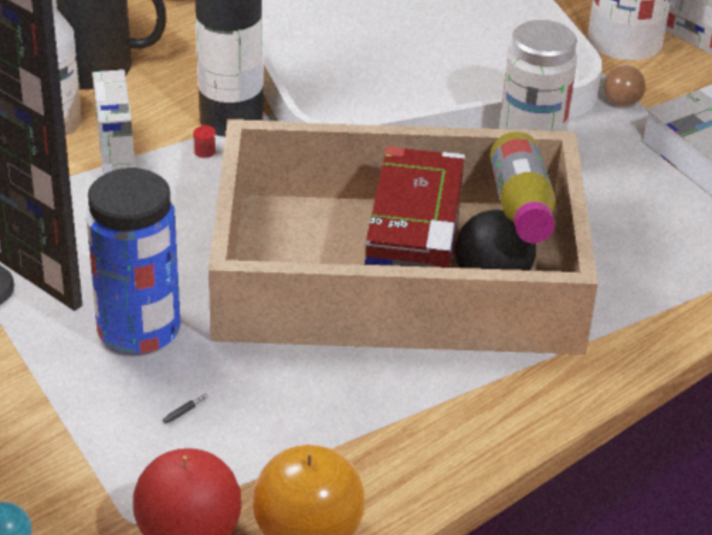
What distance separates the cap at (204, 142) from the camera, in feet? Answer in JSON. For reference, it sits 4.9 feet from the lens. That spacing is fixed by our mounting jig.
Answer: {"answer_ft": 4.9}
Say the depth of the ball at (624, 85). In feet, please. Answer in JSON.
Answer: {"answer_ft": 5.1}
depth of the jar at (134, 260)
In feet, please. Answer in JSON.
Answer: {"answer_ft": 4}
